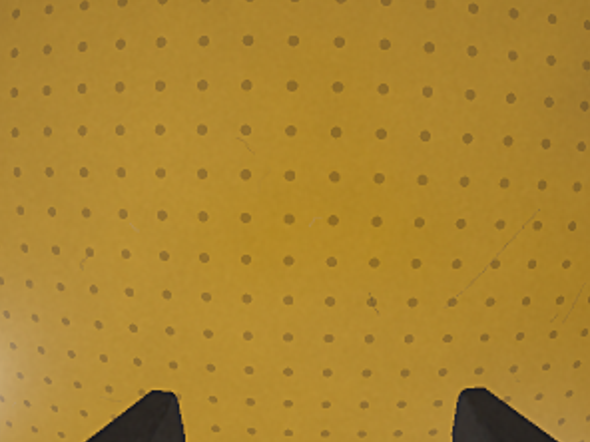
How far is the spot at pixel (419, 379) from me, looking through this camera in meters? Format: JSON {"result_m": 0.175}
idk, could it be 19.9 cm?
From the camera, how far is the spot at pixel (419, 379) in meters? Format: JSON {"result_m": 0.175}
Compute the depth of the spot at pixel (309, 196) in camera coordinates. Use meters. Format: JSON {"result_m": 0.16}
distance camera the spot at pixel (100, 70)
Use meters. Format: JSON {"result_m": 0.153}
